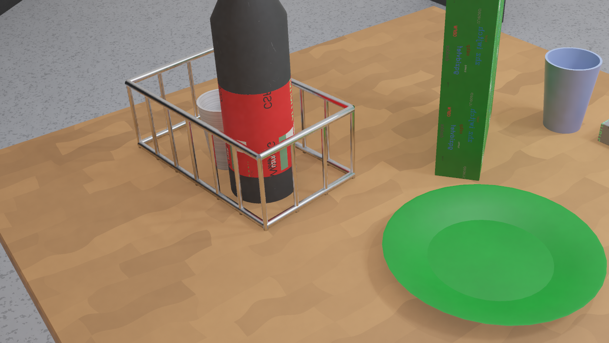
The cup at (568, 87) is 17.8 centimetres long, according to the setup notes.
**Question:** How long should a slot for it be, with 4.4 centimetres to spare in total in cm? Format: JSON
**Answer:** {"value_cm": 22.2}

